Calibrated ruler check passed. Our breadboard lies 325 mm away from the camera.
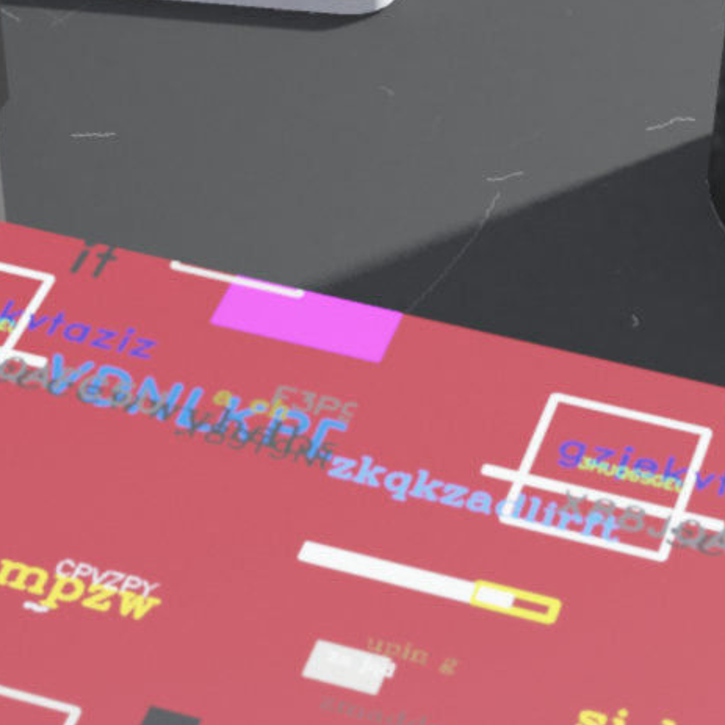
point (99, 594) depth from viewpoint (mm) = 212
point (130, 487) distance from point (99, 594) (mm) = 11
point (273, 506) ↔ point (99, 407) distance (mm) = 18
